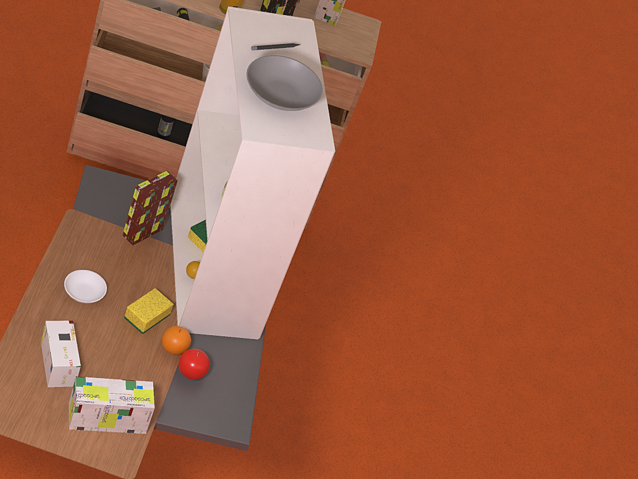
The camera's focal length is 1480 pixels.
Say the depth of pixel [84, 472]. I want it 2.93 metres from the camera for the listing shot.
4 metres
